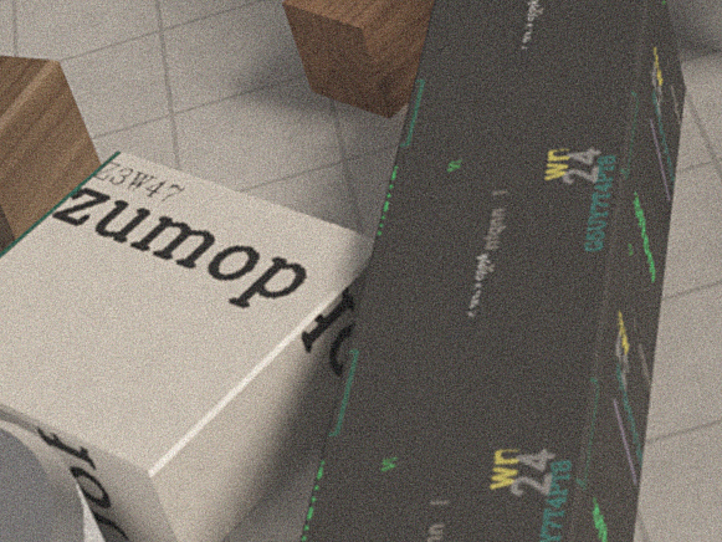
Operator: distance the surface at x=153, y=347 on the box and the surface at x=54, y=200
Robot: 89mm
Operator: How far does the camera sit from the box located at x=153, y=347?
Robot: 460mm
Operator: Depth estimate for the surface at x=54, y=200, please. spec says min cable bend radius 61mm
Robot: 539mm
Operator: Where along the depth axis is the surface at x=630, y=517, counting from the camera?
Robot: 425mm
